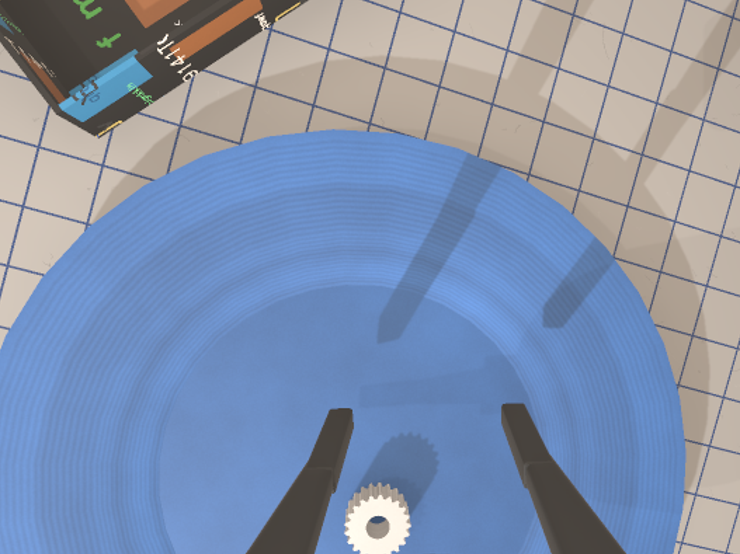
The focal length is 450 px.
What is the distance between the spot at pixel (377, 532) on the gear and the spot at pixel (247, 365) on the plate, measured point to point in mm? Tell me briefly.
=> About 84 millimeters.
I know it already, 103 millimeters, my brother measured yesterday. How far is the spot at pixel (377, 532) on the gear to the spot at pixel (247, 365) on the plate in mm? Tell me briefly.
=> Straight line: 103 millimeters.
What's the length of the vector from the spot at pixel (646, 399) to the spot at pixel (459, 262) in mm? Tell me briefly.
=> 117 millimeters
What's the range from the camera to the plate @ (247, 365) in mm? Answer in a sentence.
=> It's 223 millimeters away.
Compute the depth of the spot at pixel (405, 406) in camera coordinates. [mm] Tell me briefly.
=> 222 millimeters from the camera.
